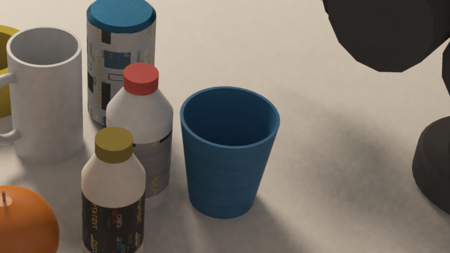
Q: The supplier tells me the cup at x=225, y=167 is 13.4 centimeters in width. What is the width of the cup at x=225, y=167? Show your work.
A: Physical size = 13.4 cm (from the question)
Answer: 13.4 cm
